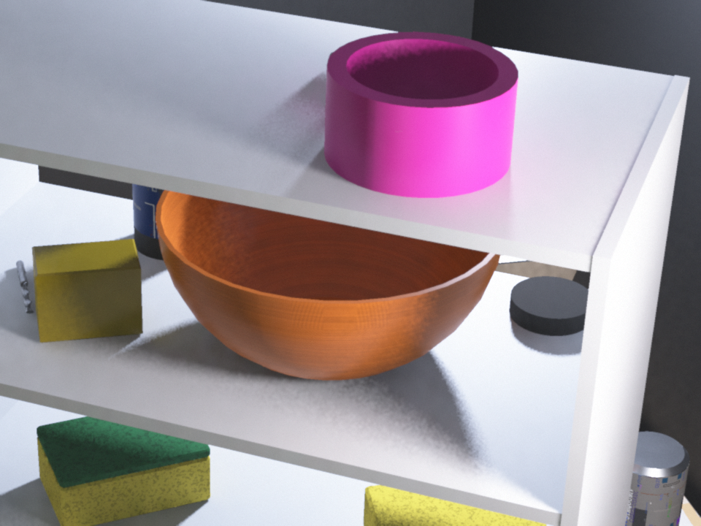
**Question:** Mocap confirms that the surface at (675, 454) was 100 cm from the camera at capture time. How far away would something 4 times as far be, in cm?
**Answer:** 400 cm

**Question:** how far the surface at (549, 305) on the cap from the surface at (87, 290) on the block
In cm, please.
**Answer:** 22.5 cm

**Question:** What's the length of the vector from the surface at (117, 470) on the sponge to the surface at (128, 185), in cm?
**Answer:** 59.8 cm

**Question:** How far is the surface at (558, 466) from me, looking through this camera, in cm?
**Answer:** 74.2 cm

